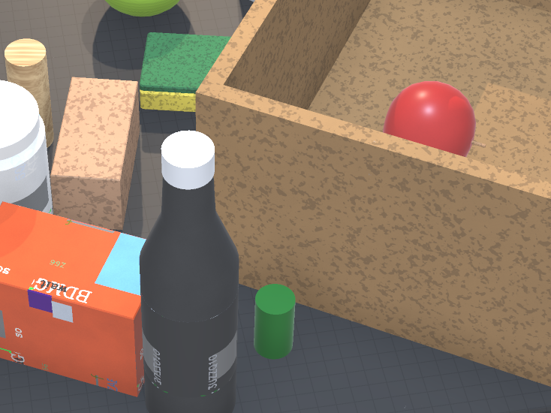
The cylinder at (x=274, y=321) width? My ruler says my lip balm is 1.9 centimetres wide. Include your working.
Distance from the camera ~ 112.2 cm
Opposite edges: (255, 320), (294, 322)
Span in pixels = sqrt((294 - 255)**2 + (322 - 320)**2) = 39 px
Focal length ~ 1700 px
Actual span = distance from the camera * span in pixels / focal length = 112.2 * 39 / 1700 = 2.6 cm
